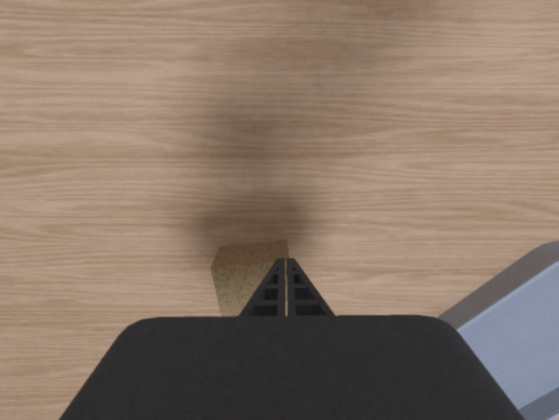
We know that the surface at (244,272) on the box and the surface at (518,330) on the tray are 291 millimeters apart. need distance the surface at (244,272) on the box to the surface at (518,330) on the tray 291 millimeters.
